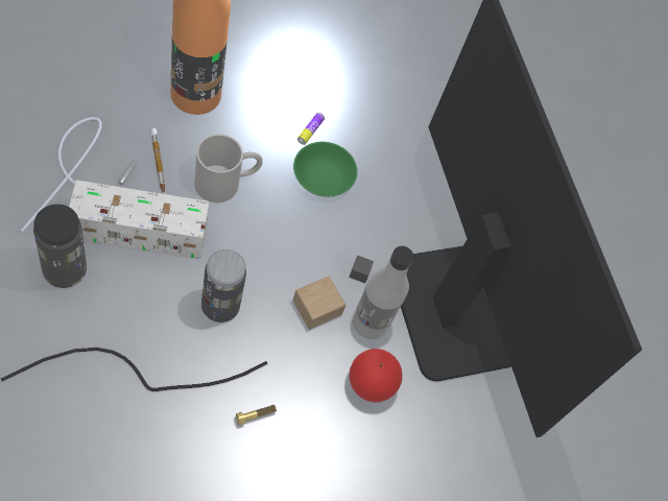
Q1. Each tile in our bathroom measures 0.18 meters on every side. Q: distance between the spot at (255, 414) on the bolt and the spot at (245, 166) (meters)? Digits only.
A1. 0.44

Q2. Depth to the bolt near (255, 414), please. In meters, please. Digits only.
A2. 1.45

